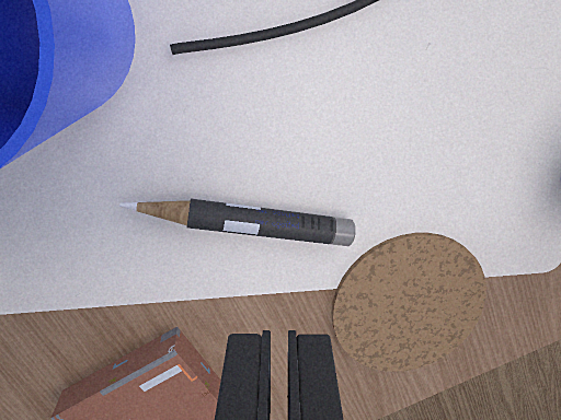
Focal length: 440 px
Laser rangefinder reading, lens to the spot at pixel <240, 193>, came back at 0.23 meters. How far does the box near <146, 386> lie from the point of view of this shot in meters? 0.24 meters
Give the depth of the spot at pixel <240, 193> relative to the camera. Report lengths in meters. 0.23 meters
